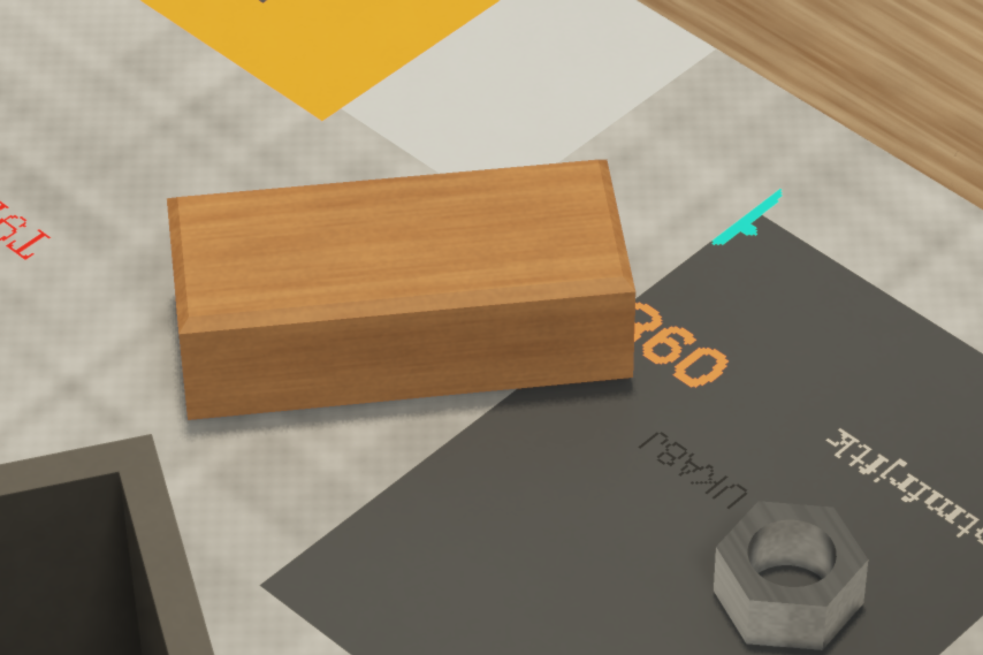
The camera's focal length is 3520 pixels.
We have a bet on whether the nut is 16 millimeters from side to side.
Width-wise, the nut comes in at 18 millimeters.
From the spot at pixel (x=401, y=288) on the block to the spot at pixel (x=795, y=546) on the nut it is 59 millimeters.
